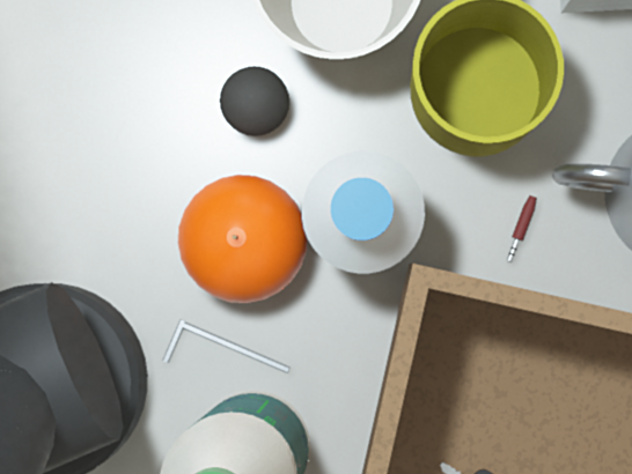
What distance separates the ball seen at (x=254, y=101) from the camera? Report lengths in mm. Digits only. 746
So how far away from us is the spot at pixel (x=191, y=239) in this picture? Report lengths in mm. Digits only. 728
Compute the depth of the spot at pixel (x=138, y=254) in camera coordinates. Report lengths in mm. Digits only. 787
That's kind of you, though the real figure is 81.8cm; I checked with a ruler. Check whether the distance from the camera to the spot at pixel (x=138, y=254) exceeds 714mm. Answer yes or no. Yes.
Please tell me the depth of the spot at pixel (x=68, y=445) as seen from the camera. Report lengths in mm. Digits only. 685
